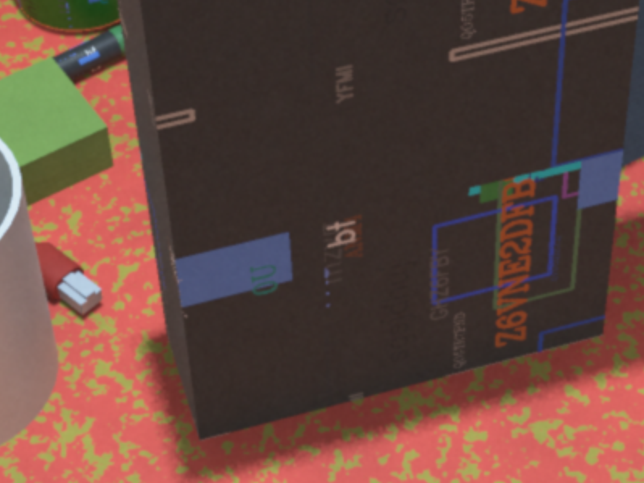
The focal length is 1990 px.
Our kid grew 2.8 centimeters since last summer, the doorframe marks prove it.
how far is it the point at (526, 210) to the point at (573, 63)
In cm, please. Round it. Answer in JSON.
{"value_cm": 7}
